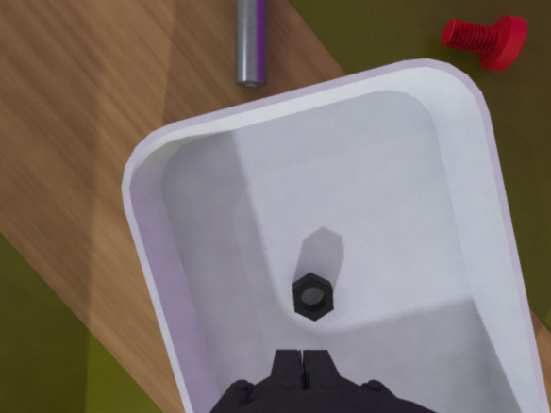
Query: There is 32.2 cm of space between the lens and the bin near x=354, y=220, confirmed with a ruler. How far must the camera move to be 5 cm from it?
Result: 27.2 cm.
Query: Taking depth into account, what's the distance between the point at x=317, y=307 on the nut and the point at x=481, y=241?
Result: ~13.9 cm.
